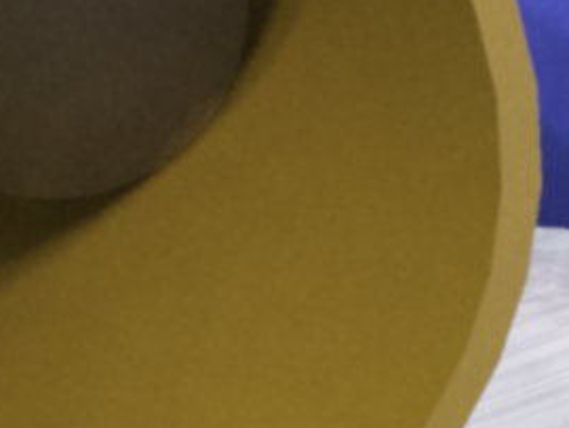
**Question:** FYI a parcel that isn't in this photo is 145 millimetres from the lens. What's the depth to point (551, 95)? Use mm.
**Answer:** 193 millimetres

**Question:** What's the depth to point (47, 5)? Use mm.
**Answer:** 177 millimetres

